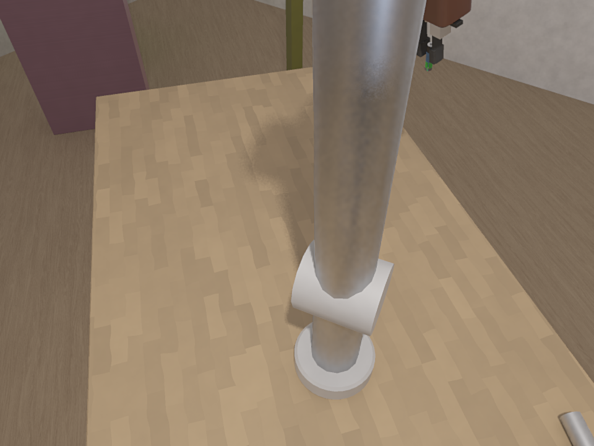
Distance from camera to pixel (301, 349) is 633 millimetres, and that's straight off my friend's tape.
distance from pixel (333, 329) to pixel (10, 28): 1860 millimetres
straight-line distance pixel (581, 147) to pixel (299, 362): 1977 millimetres
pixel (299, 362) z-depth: 620 millimetres
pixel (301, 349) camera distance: 633 millimetres
